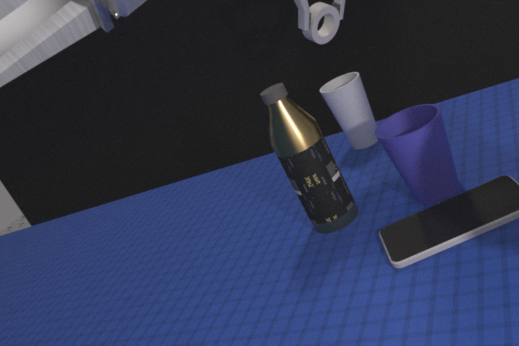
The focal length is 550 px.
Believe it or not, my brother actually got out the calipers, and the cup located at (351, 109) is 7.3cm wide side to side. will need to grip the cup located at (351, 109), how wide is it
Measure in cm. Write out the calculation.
Actual span ≈ 7.3 cm (from the question)
So the width is 7.3 cm.
